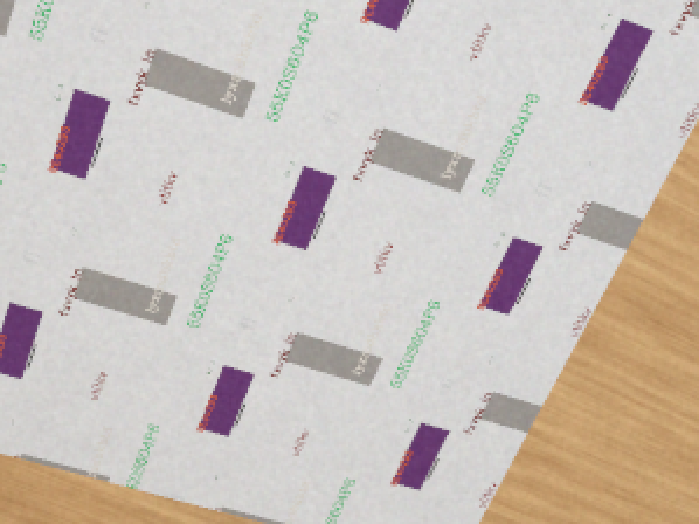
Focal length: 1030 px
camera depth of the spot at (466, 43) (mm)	298
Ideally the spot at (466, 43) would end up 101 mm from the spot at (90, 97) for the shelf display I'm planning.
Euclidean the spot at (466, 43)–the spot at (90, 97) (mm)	108
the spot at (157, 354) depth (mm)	320
